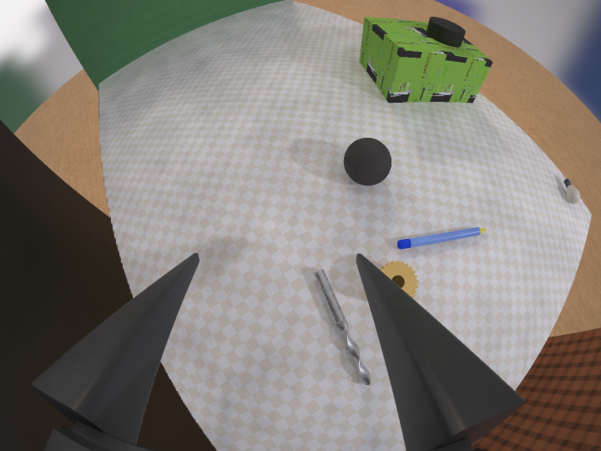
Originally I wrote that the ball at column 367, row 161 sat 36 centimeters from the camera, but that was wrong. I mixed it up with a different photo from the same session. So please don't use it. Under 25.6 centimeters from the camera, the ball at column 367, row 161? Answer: Yes.
